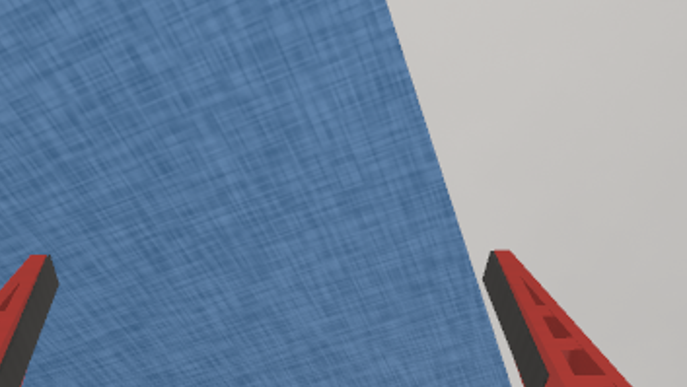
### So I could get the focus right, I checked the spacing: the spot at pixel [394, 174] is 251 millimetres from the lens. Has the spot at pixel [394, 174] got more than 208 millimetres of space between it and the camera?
Yes.

